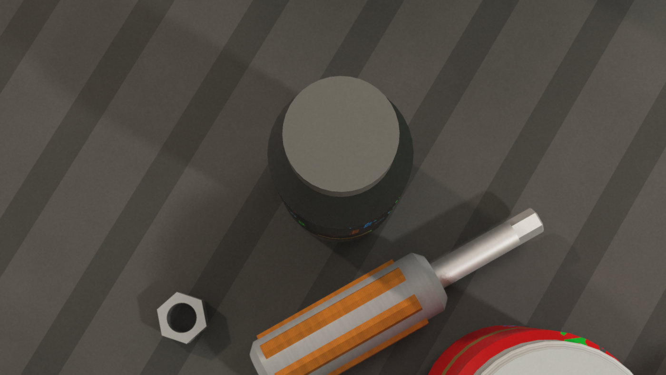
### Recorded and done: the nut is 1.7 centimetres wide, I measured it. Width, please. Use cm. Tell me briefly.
The nut has a width of 1.7 centimetres.

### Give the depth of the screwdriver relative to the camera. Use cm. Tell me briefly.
The depth of the screwdriver is 36.7 centimetres.

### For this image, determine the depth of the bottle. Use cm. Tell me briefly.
The camera is separated from the bottle by 27.7 centimetres.

